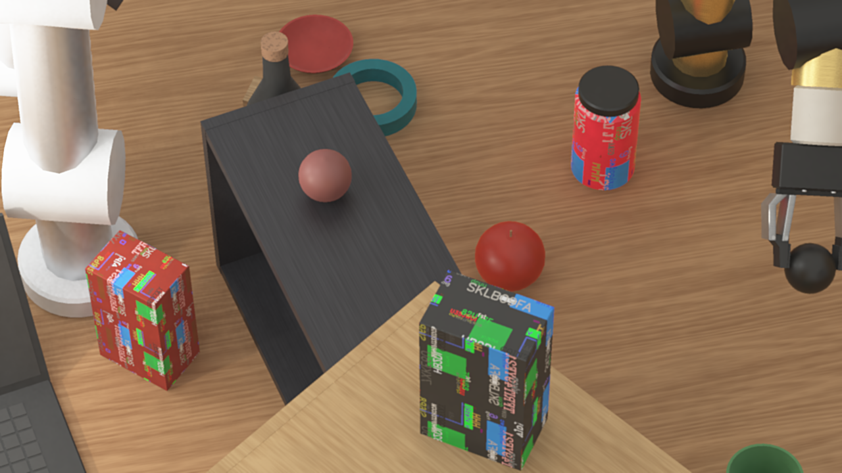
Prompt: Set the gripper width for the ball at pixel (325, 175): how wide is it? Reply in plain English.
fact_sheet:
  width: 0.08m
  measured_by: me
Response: The span of the ball at pixel (325, 175) from edge to edge is 0.08m.

